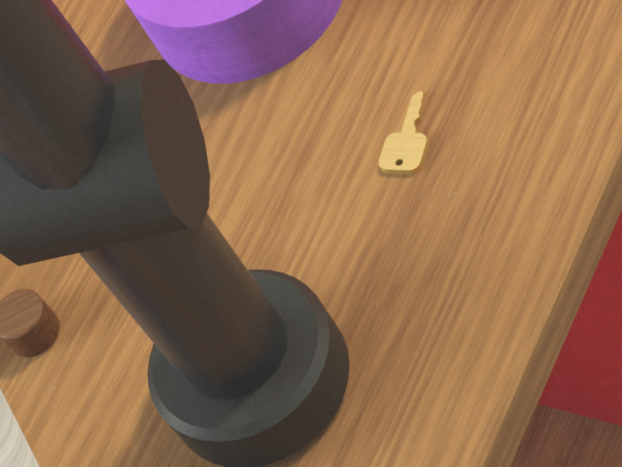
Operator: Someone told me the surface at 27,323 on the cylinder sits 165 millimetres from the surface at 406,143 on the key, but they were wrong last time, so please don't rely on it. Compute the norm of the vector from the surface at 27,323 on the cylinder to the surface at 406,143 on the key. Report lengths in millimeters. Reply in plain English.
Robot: Close to 204 millimetres.
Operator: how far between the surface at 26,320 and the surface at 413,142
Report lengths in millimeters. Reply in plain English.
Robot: approx 207 millimetres
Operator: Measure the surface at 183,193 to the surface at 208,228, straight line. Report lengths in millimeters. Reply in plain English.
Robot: Just about 56 millimetres.
